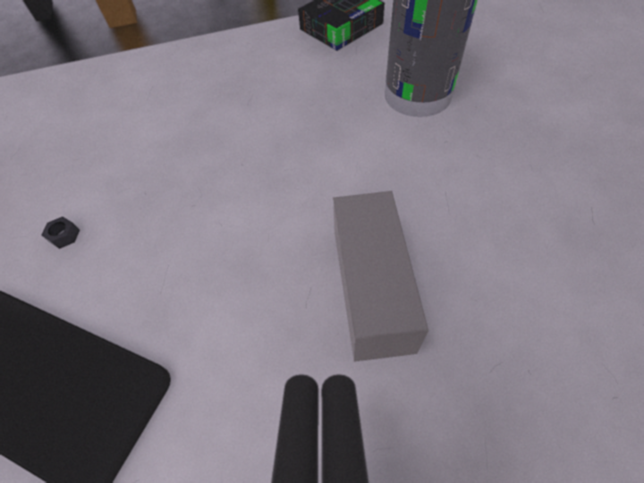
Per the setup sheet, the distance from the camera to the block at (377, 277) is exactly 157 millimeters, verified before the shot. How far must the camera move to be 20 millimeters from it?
137 millimeters
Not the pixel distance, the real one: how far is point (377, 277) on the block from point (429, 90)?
about 133 millimeters
